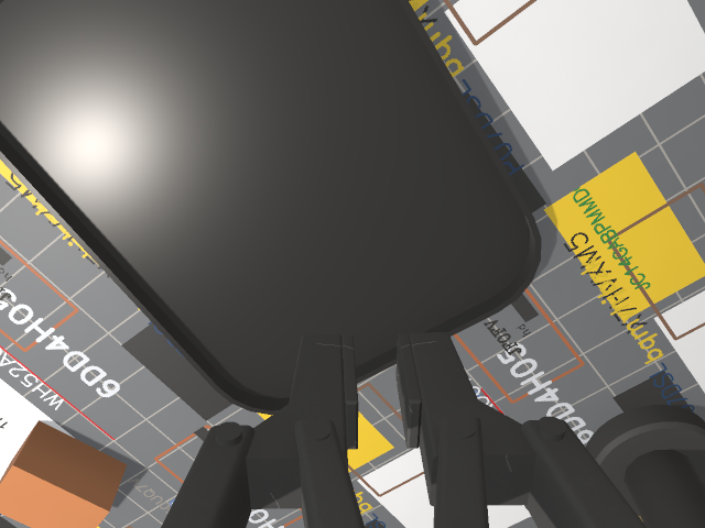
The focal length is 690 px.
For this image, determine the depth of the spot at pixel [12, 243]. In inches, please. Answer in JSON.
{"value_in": 16.5}
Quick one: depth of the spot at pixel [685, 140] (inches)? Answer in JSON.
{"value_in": 15.5}
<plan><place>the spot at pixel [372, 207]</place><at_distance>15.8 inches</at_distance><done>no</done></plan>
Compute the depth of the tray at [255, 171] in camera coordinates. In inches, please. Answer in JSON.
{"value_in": 15.5}
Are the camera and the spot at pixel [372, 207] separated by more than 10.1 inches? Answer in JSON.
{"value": true}
